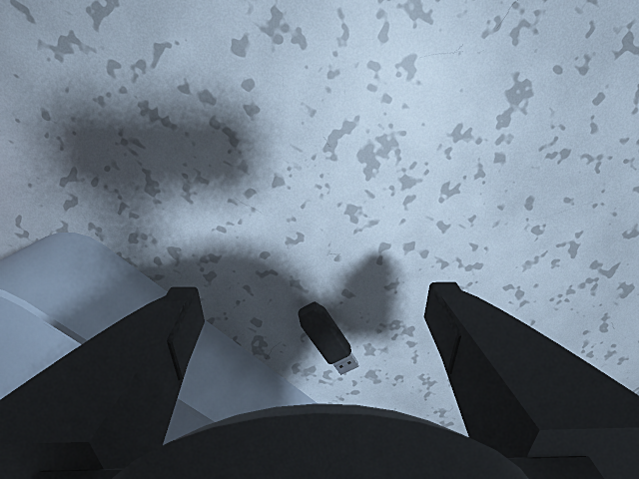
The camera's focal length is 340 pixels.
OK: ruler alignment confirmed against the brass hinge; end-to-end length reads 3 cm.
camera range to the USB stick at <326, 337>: 18 cm.
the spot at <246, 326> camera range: 19 cm.
